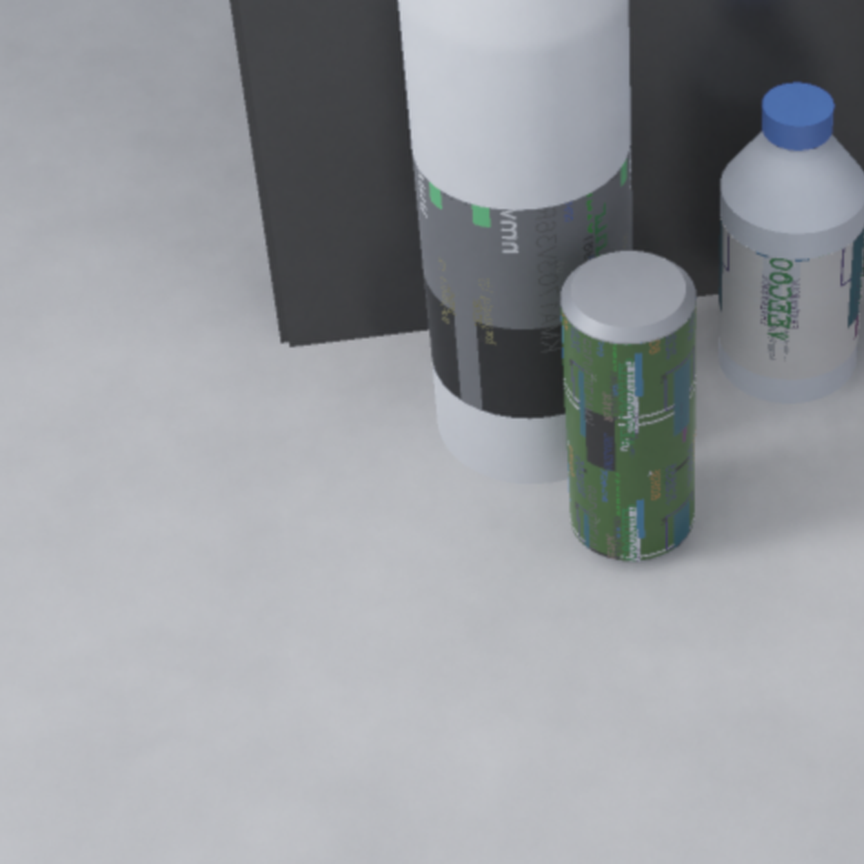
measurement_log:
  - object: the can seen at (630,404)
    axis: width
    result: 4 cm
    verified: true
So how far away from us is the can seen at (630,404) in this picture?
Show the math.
Real span: about 4.0 cm (as stated)
Endpoints: (566, 406), (693, 406)
Span in the image = 693 - 566 = 127 px
Focal length: about 2380 px
Distance from the camera = focal length * real span / span in the image = 2380 * 4.0 / 127 = 75.0 cm
